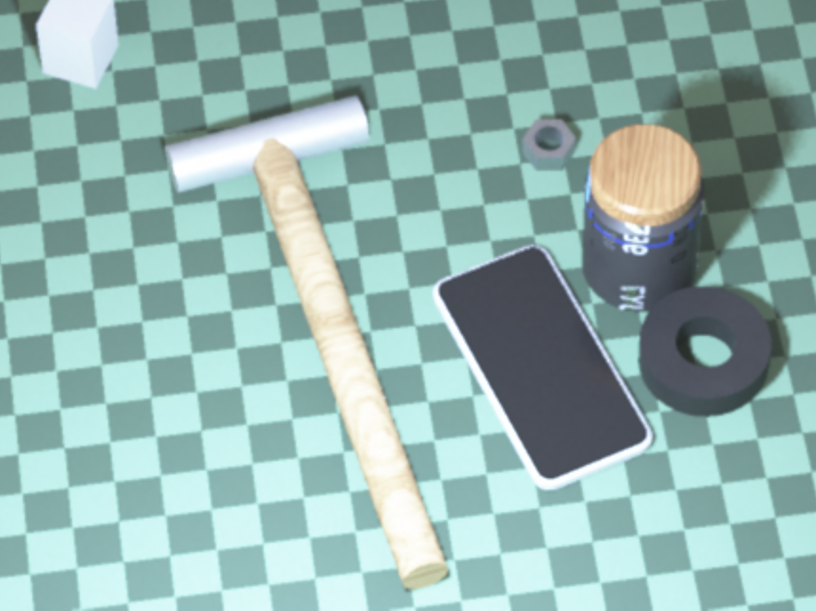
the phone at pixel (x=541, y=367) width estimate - 0.07 metres
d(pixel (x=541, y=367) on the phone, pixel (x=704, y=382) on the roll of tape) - 0.09 metres
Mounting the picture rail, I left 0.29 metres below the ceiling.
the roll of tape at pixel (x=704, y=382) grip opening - 0.07 metres
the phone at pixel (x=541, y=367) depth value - 2.18 metres
